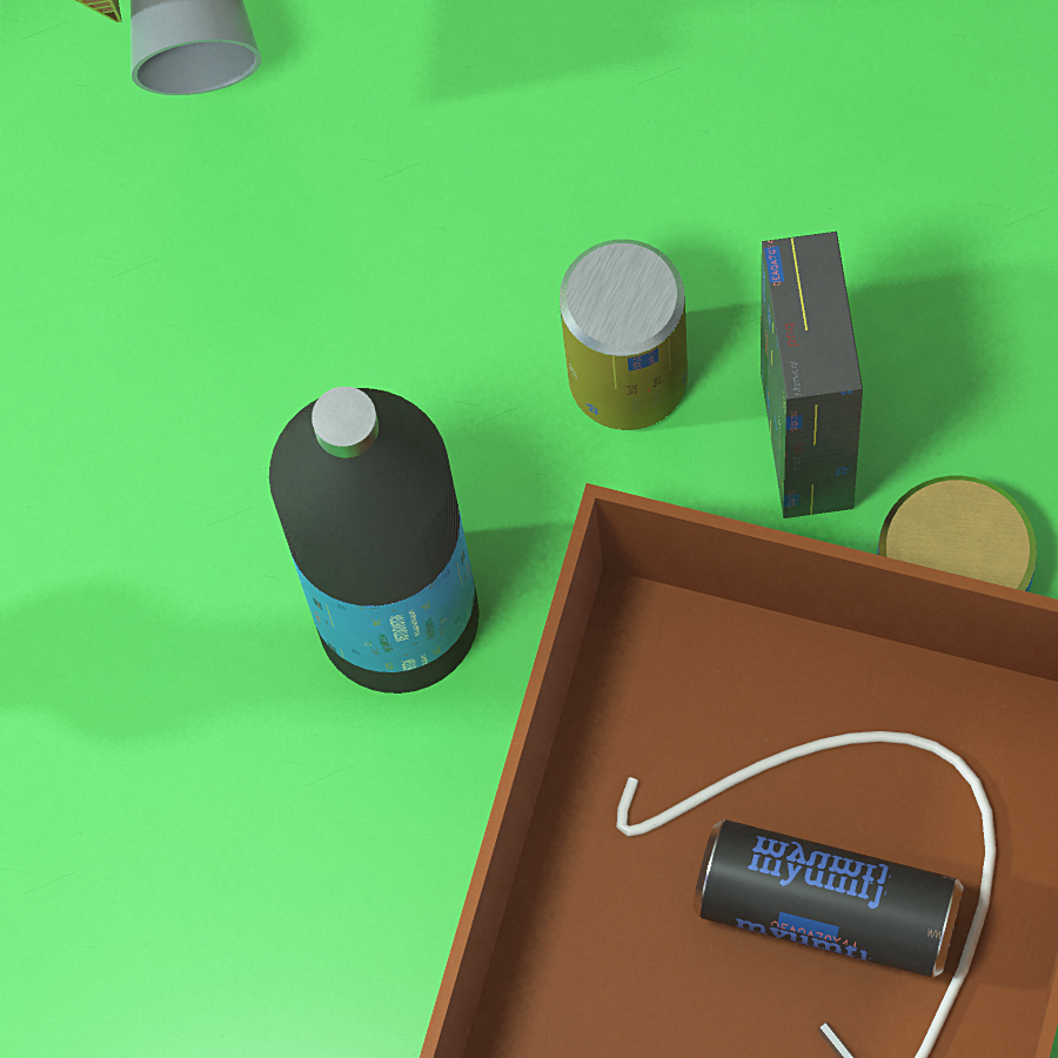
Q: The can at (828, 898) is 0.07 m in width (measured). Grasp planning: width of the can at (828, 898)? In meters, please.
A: You said it's 0.07 m.
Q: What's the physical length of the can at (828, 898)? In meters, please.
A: 0.18 m end to end.
